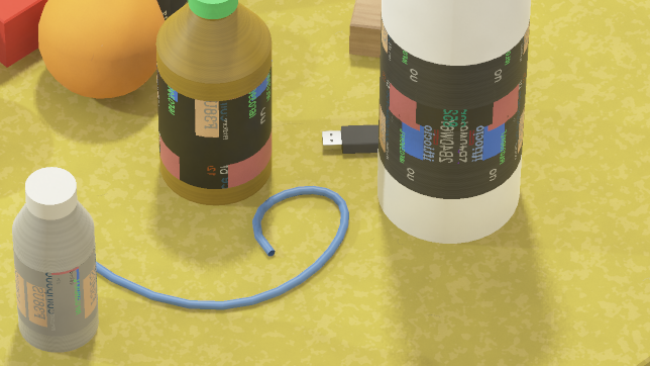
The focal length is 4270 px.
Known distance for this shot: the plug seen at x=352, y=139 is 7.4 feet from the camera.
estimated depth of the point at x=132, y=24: 7.4 feet
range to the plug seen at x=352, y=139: 7.4 feet
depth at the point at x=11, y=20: 7.5 feet
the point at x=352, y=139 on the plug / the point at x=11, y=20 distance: 0.6 feet
